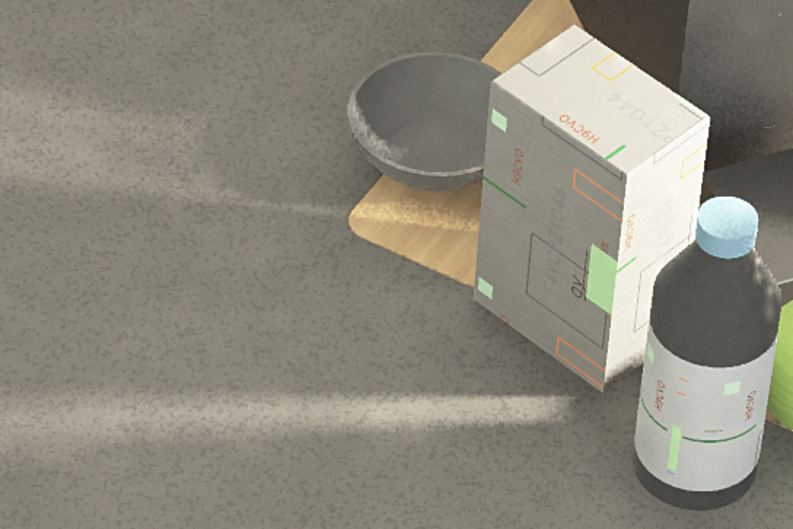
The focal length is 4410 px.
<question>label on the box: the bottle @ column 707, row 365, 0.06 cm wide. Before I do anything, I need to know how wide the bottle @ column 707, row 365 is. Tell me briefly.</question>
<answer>I think there's been a mix-up: it looks like 0.06 m, not 0.06 cm.</answer>
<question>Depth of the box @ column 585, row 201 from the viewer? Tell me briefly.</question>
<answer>Roughly 2.24 m from the viewpoint.</answer>
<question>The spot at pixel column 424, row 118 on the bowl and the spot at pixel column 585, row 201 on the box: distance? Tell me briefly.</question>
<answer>0.23 m</answer>
